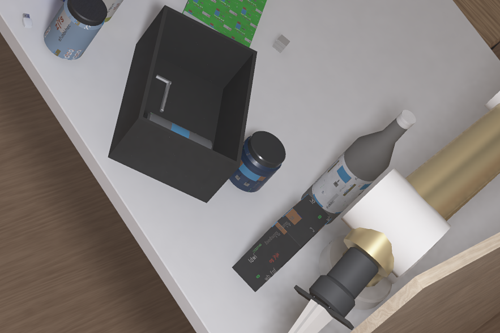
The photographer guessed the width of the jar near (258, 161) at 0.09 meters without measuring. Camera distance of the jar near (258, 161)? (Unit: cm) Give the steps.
Actual size ≈ 6.9 cm
Opposite edges: (241, 153), (274, 172)
Apparent size = √((274 - 241)² + (172 - 153)²) = 38 px
Focal length ≈ 1360 px
Distance from the camera = focal length × actual size / apparent size = 1360 × 6.9 / 38 = 246.9 cm
